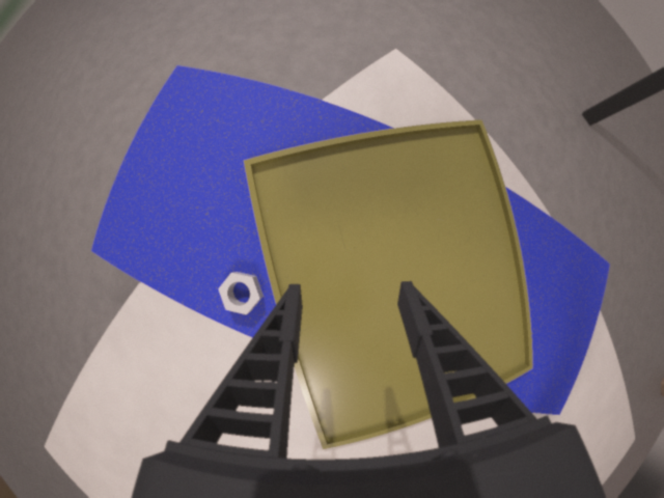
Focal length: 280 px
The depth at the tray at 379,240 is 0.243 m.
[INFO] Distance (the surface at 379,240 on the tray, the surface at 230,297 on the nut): 0.14 m.
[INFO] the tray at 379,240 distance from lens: 0.243 m.
